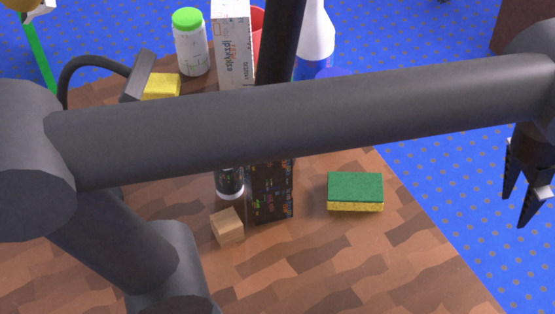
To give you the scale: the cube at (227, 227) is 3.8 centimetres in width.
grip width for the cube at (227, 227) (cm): 3.8
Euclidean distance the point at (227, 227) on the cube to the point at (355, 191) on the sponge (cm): 17.7
